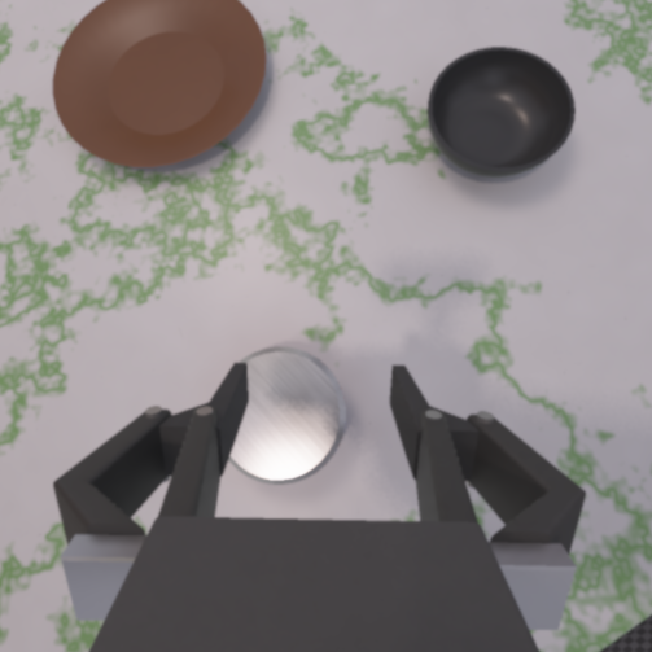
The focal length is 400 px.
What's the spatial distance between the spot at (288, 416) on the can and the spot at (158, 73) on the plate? ~312 mm
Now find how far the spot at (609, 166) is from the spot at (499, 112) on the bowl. They're about 92 mm apart.
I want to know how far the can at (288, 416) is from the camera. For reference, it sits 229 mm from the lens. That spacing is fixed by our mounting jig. Using the given value, 229 mm.
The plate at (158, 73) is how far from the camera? The camera is 310 mm from the plate at (158, 73).
